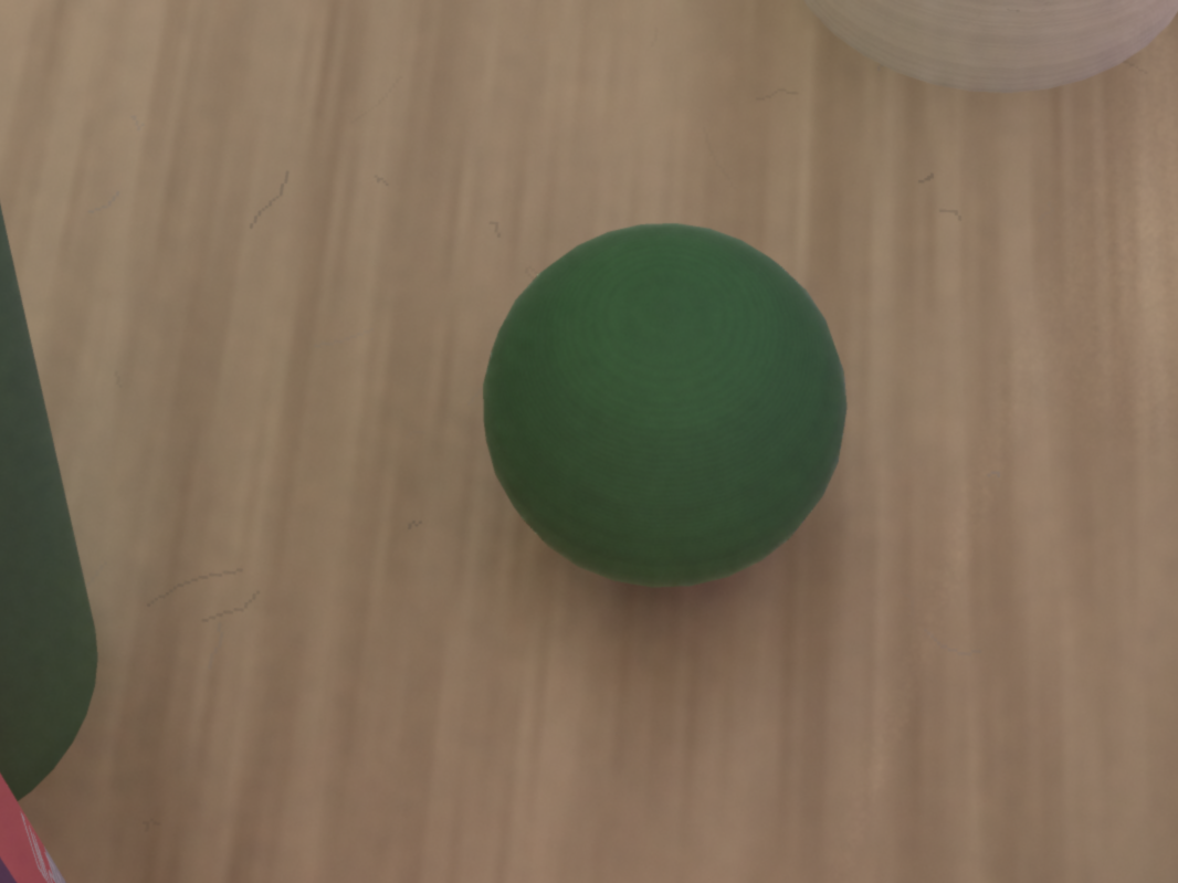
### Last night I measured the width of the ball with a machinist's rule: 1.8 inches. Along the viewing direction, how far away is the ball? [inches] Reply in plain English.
In camera coordinates, the ball has a depth of 12.4 inches.

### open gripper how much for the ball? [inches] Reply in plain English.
Measured across, the ball comes to 1.8 inches.

